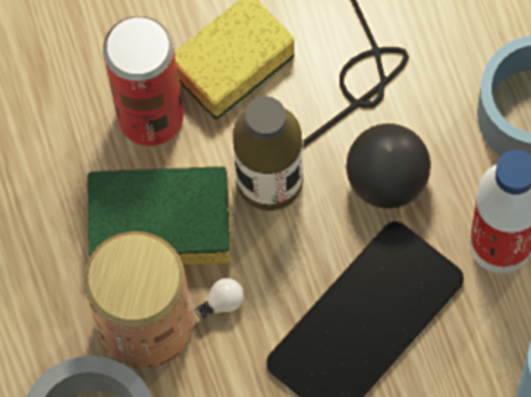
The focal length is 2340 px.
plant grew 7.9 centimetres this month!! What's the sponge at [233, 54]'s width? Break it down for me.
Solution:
Depth ≈ 185.1 cm
Edge pixels: (208, 25), (258, 85)
Size in the image = √((258 − 208)² + (85 − 25)²) = 78 px
Real size = depth × size in the image / focal length = 185.1 × 78 / 2340 = 6.2 cm
